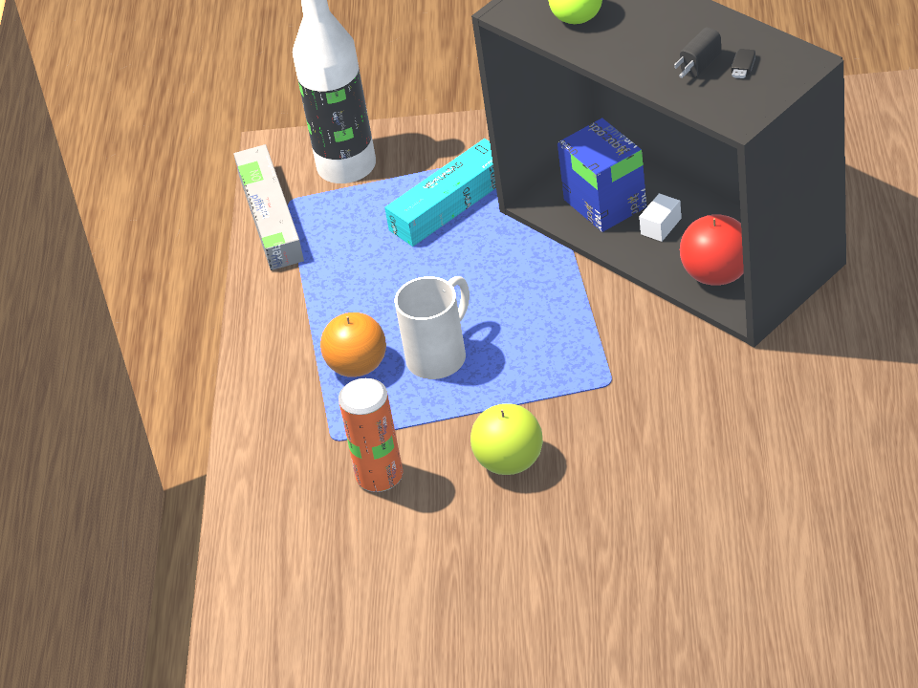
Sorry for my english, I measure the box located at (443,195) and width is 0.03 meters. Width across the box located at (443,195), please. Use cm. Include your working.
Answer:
True size ~ 3.0 cm (given)
No estimate is needed, so the answer is 3.0 cm.
